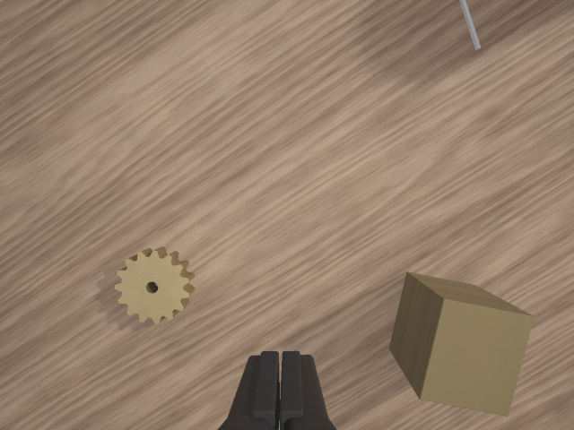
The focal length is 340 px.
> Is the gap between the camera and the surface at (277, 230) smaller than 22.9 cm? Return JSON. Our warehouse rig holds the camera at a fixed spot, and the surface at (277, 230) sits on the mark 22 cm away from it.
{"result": true}
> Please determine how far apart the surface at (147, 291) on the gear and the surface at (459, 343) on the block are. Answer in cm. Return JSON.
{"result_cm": 17.7}
